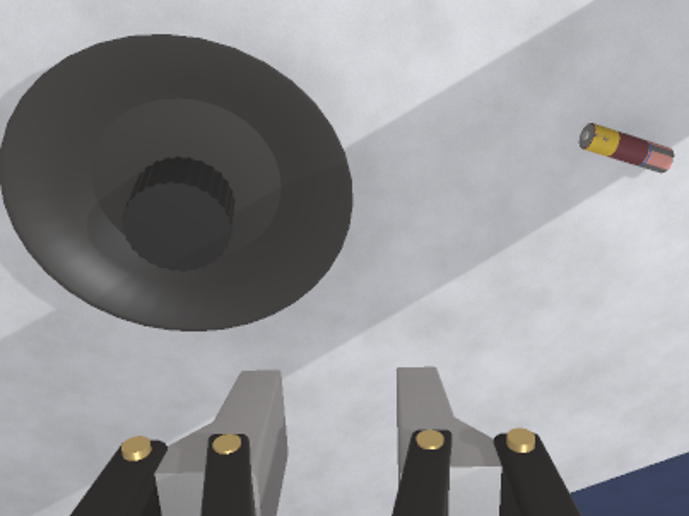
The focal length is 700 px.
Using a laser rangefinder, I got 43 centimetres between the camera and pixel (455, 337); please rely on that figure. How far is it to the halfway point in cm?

21.5 cm

